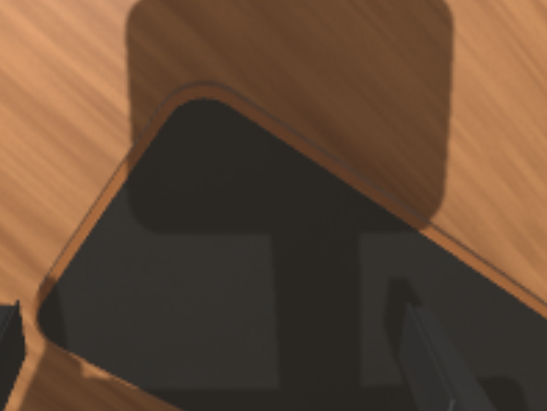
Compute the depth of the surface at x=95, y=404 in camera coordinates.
17.6 cm.

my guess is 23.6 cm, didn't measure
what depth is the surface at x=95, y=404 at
17.6 cm.

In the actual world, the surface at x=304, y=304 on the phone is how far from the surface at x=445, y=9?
I'd say 7.3 cm.

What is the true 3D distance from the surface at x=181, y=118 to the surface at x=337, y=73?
They're about 3.4 cm apart.

